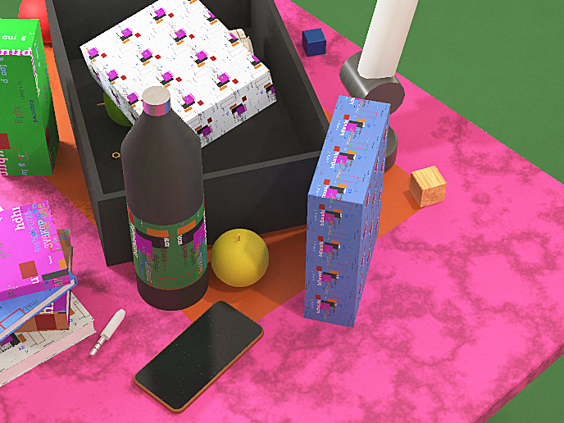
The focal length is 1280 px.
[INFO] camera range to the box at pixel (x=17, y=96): 5 feet
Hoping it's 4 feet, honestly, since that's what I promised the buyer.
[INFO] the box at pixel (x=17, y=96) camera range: 5 feet
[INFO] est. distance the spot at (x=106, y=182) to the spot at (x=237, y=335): 1 foot
